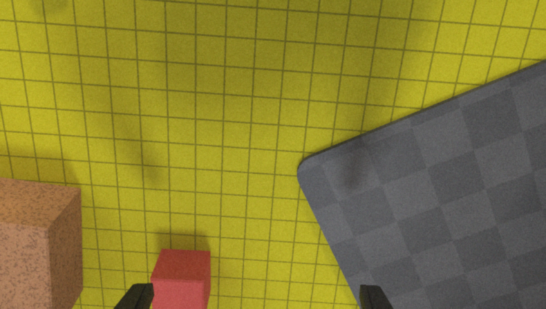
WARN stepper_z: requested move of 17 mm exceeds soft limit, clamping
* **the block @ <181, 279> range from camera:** 194 mm
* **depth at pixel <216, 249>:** 214 mm
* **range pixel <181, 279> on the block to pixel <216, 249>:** 25 mm
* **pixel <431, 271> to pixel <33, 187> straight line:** 179 mm
